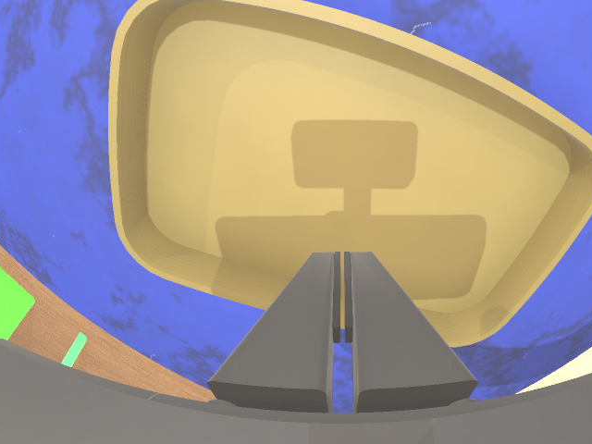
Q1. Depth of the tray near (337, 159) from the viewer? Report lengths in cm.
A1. 16.2cm

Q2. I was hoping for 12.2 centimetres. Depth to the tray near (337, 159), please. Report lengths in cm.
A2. 16.2cm

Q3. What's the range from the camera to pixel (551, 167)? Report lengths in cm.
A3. 14cm

